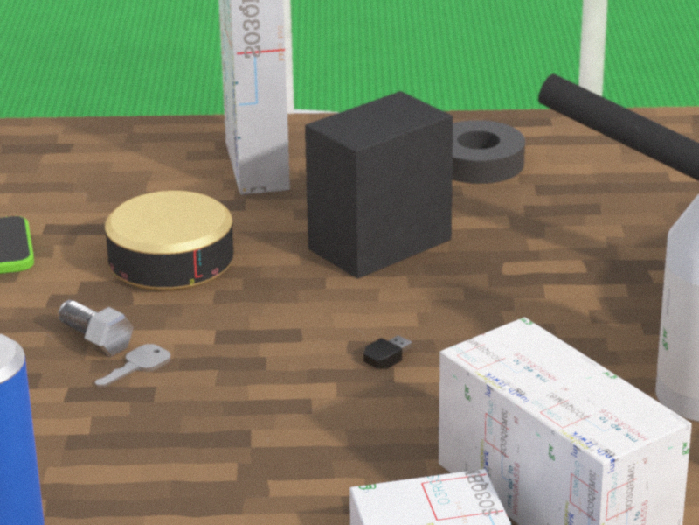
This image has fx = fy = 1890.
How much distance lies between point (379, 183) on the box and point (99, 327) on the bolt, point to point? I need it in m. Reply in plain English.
The direct distance between point (379, 183) on the box and point (99, 327) on the bolt works out to 0.209 m.

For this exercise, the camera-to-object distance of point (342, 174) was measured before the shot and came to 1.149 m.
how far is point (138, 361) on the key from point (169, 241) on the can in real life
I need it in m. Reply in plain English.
Measured in 3D, the distance from point (169, 241) on the can to point (138, 361) on the key is 0.095 m.

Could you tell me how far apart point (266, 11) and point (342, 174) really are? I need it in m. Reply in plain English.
Going straight from point (266, 11) to point (342, 174) covers 0.135 m.

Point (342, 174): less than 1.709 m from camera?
yes

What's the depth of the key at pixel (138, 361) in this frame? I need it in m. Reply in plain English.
The distance from the camera to the key at pixel (138, 361) is 1.088 m.

